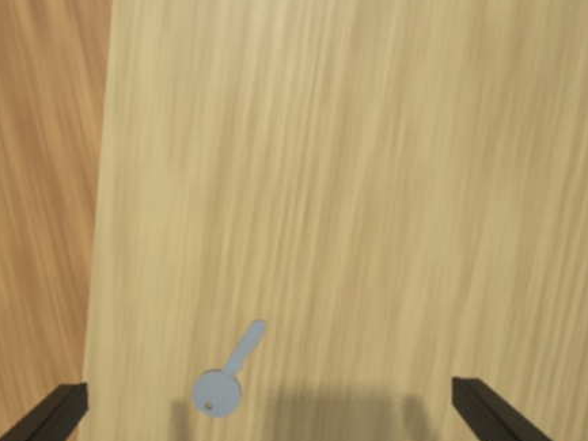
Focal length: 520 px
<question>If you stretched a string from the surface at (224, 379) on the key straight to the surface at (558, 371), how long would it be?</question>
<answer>Roughly 167 millimeters</answer>
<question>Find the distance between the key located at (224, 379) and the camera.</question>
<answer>Roughly 263 millimeters</answer>
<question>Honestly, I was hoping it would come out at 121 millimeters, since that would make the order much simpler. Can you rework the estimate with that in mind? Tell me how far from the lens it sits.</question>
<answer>Roughly 263 millimeters</answer>
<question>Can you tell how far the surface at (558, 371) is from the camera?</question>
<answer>Roughly 267 millimeters</answer>
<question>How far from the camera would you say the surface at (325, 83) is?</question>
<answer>Roughly 245 millimeters</answer>
